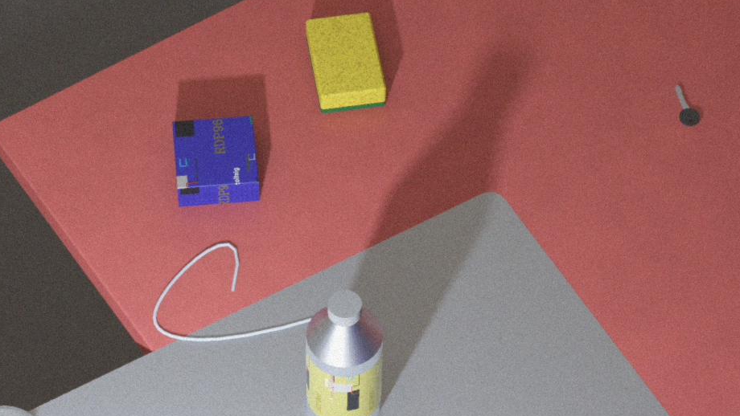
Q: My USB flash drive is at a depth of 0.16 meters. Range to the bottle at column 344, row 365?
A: about 2.58 meters
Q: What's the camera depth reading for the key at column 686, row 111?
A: about 2.9 meters
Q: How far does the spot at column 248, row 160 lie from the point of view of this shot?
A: about 2.82 meters
